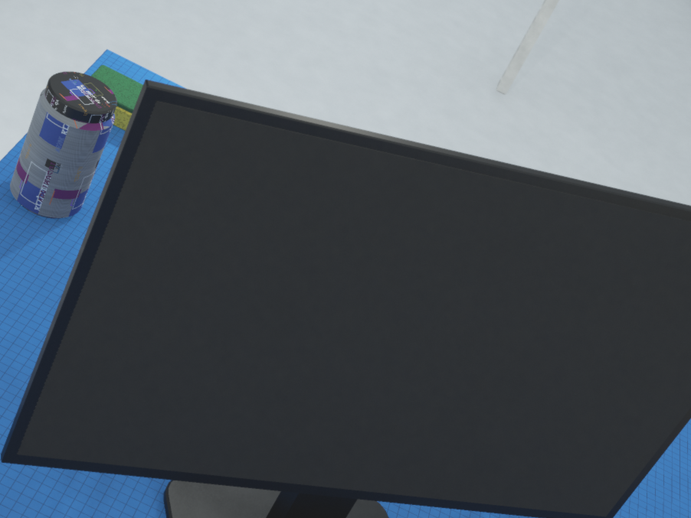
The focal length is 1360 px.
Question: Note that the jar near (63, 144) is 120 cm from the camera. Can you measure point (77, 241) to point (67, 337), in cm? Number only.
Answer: 42.4

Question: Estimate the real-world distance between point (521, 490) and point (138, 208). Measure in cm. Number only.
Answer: 42

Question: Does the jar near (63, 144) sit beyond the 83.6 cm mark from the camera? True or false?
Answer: true

